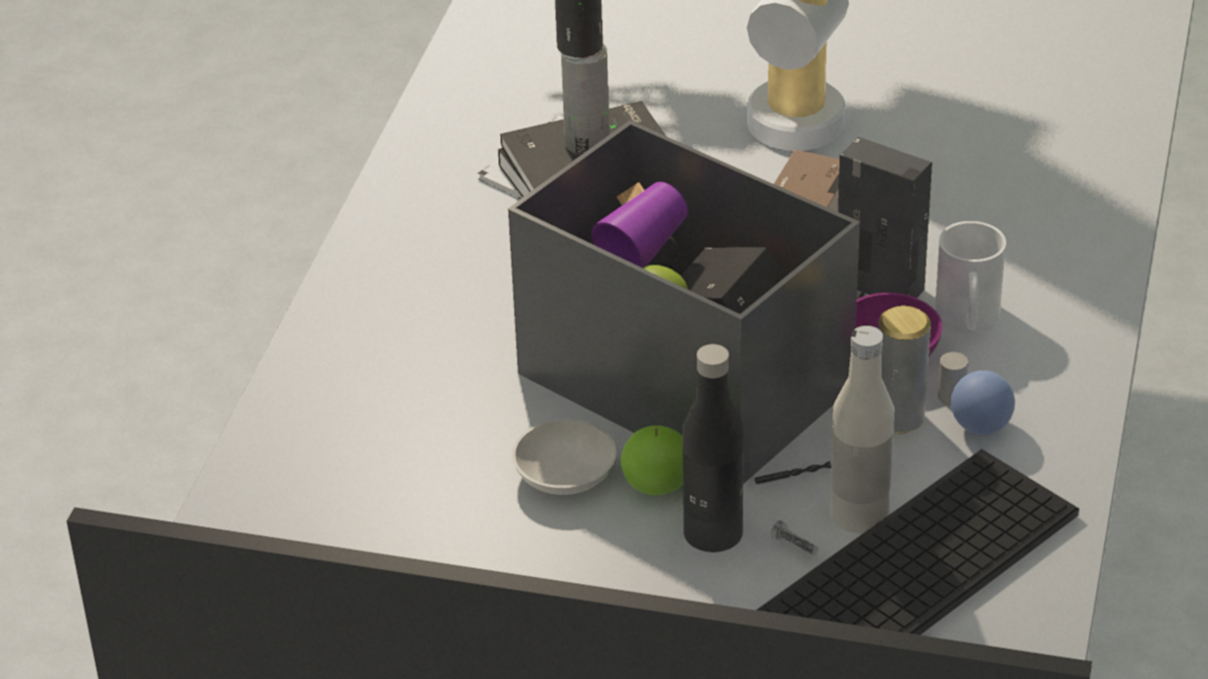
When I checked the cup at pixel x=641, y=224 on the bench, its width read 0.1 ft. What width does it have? 0.1 ft
